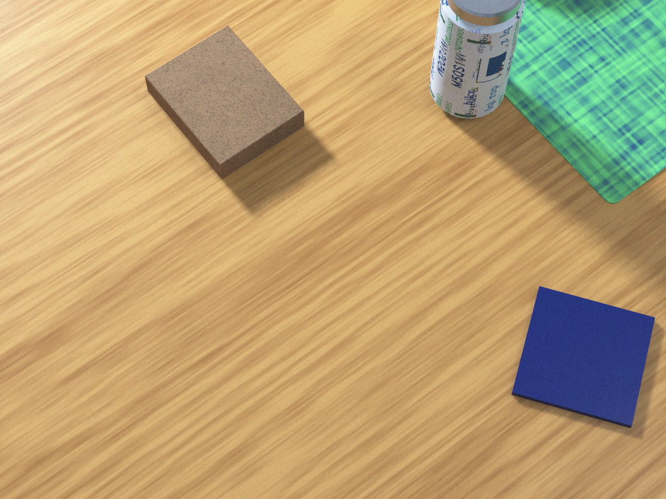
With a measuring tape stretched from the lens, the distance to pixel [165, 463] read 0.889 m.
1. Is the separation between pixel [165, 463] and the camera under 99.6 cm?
Yes.
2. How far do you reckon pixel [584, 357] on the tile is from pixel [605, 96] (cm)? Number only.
20.7
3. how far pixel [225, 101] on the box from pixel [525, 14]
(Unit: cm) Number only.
24
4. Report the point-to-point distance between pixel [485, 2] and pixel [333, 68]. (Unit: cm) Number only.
16.3
